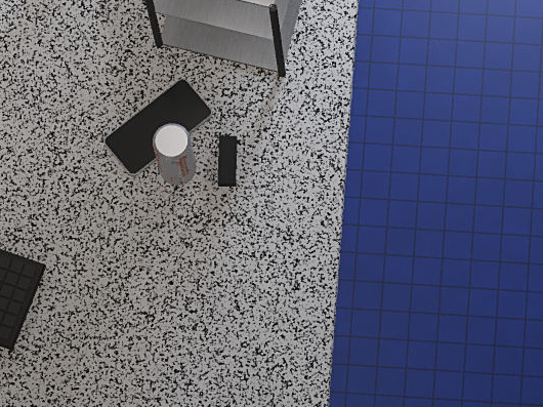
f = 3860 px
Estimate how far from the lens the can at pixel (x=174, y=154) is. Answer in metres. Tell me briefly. The can at pixel (x=174, y=154) sits 5.34 metres from the camera.
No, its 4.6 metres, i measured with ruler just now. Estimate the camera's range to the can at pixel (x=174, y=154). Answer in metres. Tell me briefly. Measured from the camera, the can at pixel (x=174, y=154) is 4.6 metres away.
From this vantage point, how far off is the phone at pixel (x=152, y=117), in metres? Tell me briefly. The depth of the phone at pixel (x=152, y=117) is 4.73 metres.
